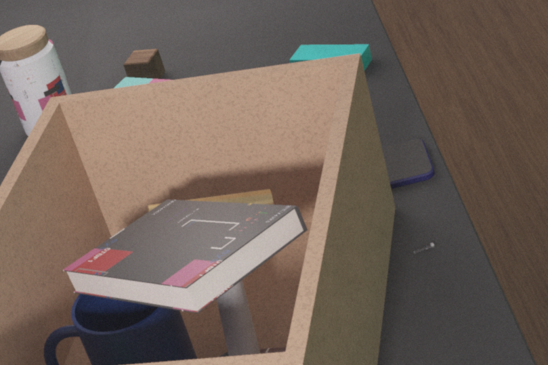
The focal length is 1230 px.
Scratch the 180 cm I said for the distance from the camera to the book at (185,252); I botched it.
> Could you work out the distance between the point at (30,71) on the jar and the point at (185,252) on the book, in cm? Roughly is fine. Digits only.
56
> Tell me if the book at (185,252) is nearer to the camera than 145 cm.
yes
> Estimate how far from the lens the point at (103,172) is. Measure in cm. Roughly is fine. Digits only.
119
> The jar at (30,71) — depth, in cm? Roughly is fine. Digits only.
141
